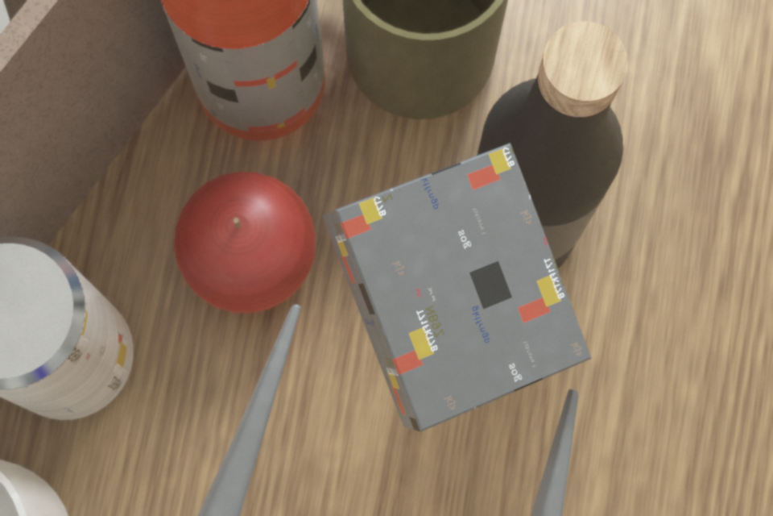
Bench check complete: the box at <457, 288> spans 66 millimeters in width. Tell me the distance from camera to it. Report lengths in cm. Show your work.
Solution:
True size ≈ 6.6 cm (as stated)
Edge pixels: (364, 325), (551, 253)
Size in pixels = √((551 − 364)² + (325 − 253)²) = 200 px
Focal length ≈ 1330 px
Depth = focal length × true size ÷ size in pixels = 1330 × 6.6 ÷ 200 = 43.9 cm
